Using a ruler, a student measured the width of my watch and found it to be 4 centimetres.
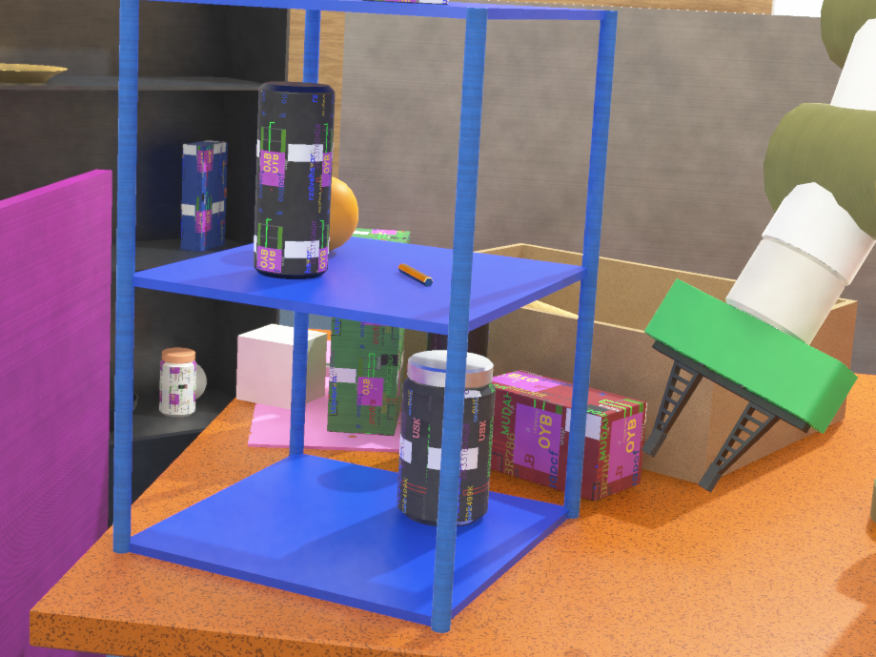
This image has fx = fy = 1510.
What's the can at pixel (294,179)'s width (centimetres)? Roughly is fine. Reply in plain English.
For the can at pixel (294,179), the width is 5 centimetres.
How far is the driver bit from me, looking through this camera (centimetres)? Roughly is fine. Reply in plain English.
The range from the camera to the driver bit is 107 centimetres.
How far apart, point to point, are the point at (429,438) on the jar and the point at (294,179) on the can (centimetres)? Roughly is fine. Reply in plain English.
Straight-line distance, the point at (429,438) on the jar to the point at (294,179) on the can: 23 centimetres.
